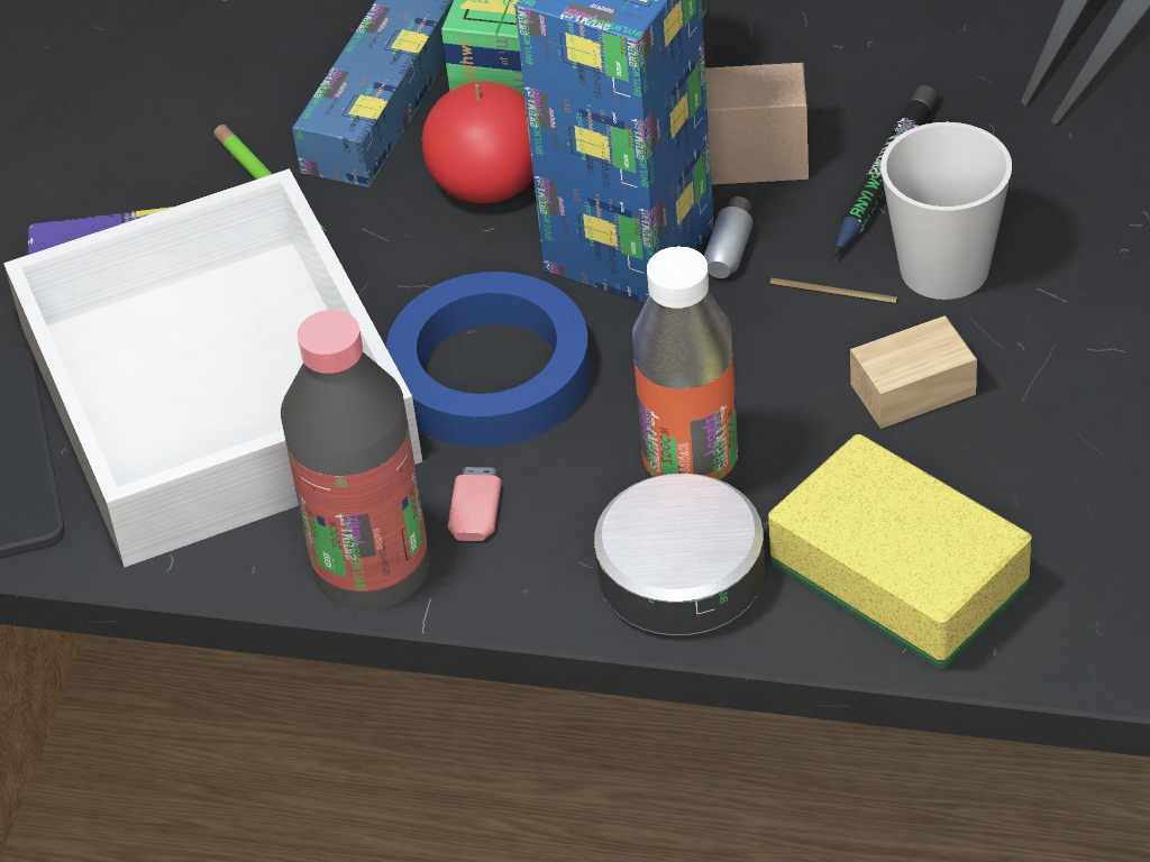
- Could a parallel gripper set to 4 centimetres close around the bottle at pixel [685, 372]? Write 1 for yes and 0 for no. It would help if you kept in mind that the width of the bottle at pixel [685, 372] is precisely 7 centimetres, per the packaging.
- 0
